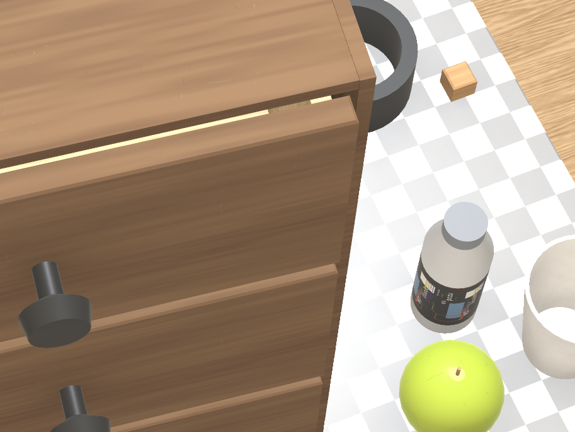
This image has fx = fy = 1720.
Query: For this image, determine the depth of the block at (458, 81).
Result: About 1343 mm from the camera.
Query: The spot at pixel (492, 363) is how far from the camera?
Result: I'd estimate 1198 mm.
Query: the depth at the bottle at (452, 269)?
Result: Looks like 1181 mm.
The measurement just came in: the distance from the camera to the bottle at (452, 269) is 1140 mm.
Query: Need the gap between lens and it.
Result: Depth: 1140 mm.
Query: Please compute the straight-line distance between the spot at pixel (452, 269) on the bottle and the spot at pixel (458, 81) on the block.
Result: I get 208 mm.
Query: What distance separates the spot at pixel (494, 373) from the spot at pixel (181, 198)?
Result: It comes to 578 mm.
